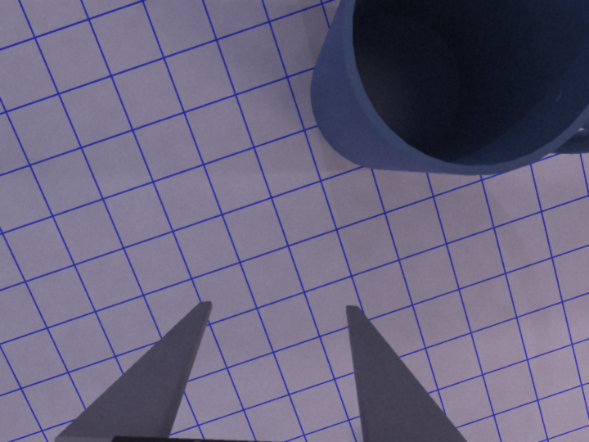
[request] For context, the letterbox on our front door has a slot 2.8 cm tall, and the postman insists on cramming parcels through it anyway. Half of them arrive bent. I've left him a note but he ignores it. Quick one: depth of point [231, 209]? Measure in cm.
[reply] 21.9 cm
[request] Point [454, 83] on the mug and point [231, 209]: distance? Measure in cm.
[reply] 14.3 cm
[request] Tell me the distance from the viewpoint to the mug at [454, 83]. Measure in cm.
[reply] 21.1 cm
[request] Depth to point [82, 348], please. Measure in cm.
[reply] 22.7 cm
